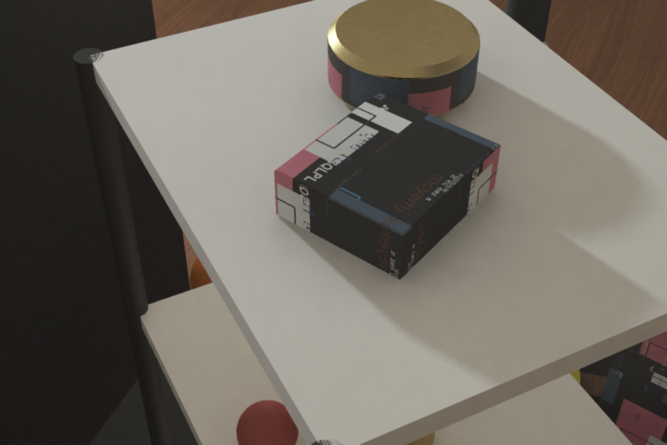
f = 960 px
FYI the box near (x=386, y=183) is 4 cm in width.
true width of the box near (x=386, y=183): 4 cm
